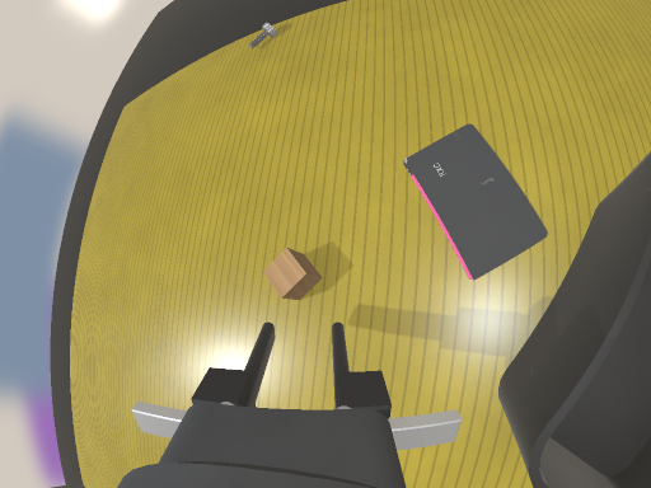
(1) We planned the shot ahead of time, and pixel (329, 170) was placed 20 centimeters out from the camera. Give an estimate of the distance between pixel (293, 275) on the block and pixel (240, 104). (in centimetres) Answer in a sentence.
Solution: The Euclidean distance from pixel (293, 275) on the block to pixel (240, 104) measures 19 centimeters.
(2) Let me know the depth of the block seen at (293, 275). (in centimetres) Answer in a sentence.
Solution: The range from the camera to the block seen at (293, 275) is 16.9 centimeters.
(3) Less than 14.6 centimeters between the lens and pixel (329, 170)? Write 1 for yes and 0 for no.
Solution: 0
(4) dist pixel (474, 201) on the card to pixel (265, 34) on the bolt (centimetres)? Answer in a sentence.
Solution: The direct distance between pixel (474, 201) on the card and pixel (265, 34) on the bolt works out to 27.5 centimeters.
